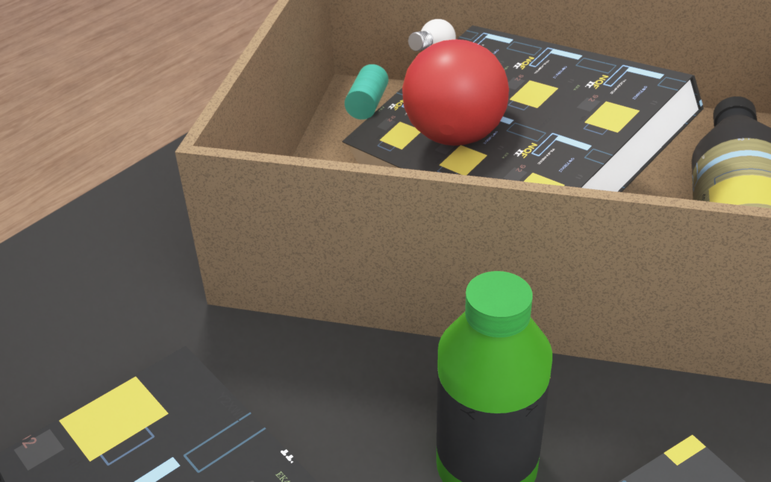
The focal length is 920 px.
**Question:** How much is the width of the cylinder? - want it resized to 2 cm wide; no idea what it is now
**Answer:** 2.3 cm

